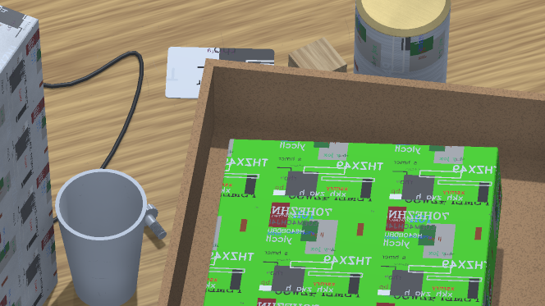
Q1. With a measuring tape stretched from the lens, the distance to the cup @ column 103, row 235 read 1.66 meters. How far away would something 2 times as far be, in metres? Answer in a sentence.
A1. It works out to 3.32 meters.

